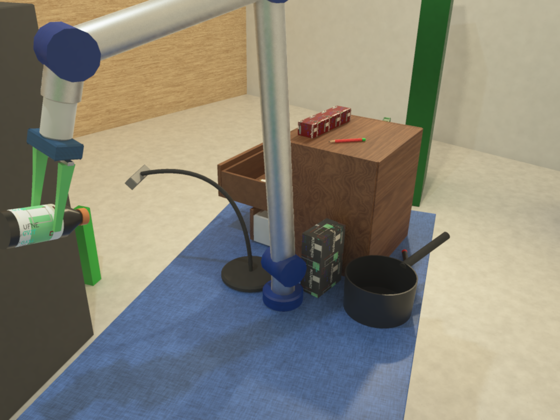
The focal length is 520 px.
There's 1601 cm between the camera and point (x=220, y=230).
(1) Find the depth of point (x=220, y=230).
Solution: I think there's been a mix-up: it looks like 1601 millimeters, not 1601 cm.
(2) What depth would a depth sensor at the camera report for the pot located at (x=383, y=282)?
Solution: The depth is 1333 millimeters.
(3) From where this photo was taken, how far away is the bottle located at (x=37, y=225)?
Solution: Roughly 833 millimeters from the viewpoint.
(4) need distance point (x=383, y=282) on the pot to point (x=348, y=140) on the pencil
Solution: 372 millimeters
